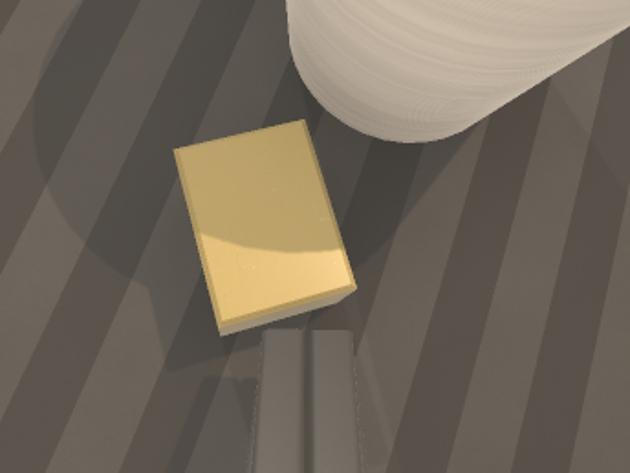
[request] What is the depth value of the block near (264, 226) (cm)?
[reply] 13 cm
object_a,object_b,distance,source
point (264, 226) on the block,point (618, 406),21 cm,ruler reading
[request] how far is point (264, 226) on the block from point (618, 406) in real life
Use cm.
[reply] 21 cm
